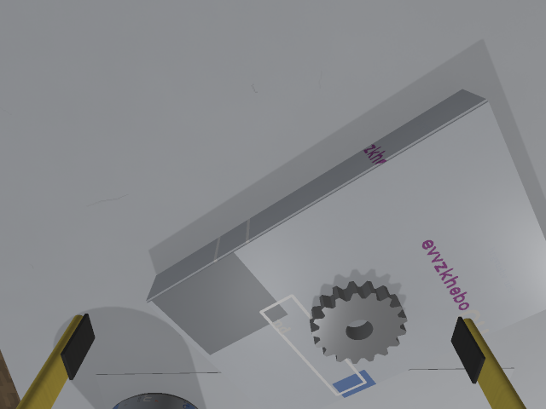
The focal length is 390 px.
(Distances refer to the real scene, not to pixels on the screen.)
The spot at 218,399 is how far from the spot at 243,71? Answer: 0.226 m
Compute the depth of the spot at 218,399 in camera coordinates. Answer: 0.277 m
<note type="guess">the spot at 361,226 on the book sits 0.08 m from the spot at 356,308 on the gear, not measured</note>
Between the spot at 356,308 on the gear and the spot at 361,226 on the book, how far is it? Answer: 0.045 m
